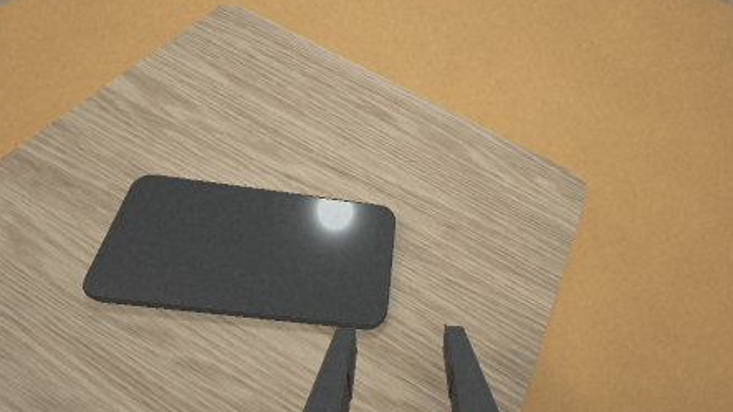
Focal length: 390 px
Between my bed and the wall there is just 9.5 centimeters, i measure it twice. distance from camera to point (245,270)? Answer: approx. 21.1 centimeters
